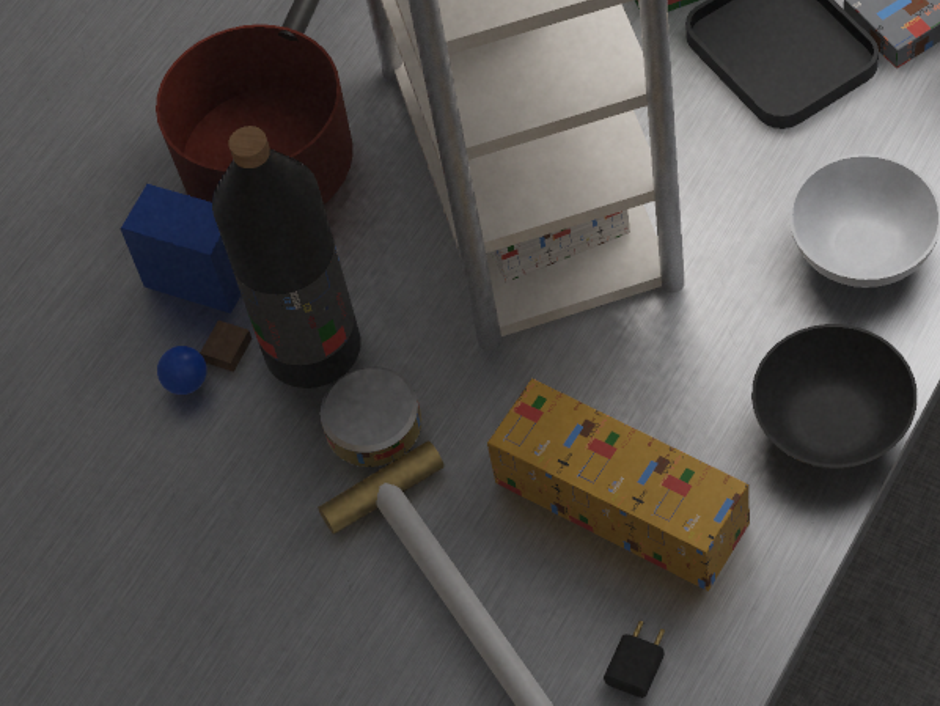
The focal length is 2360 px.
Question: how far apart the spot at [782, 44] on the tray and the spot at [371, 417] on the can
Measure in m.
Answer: 0.56 m

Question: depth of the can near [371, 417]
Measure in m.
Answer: 2.03 m

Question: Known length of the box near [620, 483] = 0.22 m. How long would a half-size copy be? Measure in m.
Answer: 0.11 m

